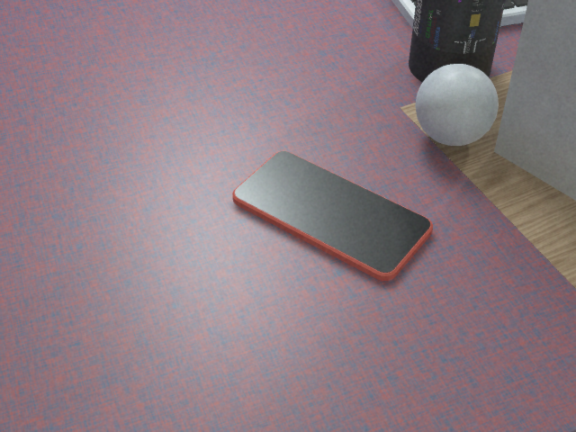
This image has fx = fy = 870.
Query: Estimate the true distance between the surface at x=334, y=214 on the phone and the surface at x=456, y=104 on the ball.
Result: It comes to 131 millimeters.
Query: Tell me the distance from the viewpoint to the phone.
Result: The depth is 660 millimeters.
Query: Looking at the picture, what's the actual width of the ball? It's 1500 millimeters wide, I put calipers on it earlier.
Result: That 1500 millimeters doesn't fit this picture. I'd estimate 65 millimeters.
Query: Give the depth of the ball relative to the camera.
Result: Around 682 millimeters.
